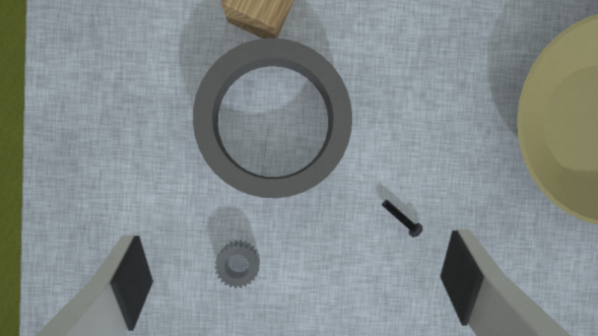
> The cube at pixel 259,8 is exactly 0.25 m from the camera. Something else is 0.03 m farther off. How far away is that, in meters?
0.28
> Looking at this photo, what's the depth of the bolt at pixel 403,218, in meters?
0.3
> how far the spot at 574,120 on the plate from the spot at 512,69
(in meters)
0.06
